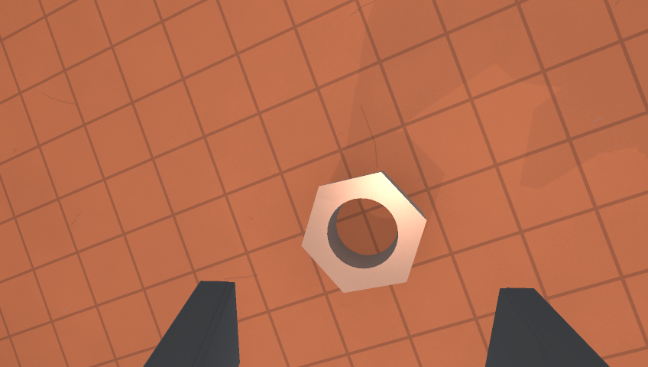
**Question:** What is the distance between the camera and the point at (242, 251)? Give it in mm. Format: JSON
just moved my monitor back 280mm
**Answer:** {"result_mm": 168}

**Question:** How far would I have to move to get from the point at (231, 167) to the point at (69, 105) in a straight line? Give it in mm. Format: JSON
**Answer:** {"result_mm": 83}

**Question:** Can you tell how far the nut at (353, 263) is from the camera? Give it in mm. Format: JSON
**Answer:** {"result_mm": 143}

